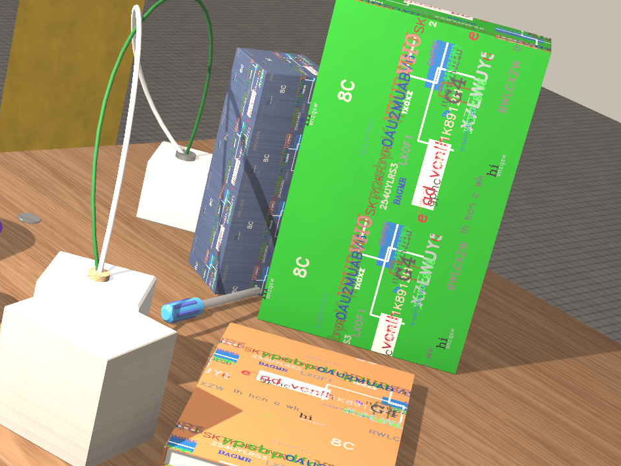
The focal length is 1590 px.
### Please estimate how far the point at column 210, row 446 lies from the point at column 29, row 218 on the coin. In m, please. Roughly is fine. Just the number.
0.44

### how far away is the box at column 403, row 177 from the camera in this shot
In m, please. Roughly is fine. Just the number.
1.39

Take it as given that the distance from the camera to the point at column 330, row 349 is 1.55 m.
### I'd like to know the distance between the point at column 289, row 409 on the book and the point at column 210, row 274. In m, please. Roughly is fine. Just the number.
0.28

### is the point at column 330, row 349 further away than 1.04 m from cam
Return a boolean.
true

